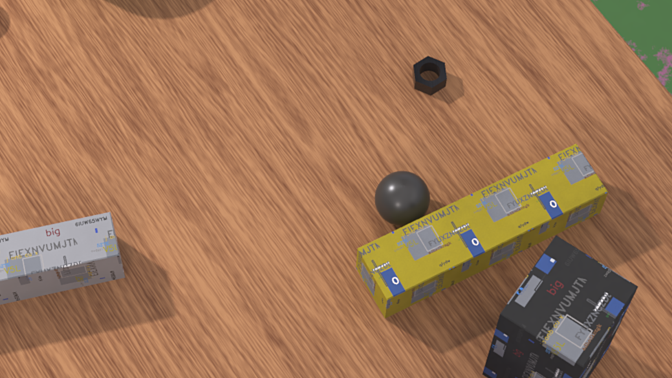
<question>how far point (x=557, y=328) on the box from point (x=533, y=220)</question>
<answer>approx 0.148 m</answer>
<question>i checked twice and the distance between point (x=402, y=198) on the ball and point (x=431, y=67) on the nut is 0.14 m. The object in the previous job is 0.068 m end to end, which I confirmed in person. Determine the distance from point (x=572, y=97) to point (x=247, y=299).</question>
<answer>0.312 m</answer>
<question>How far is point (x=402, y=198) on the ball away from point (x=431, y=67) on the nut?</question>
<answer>I'll go with the given 0.14 m.</answer>
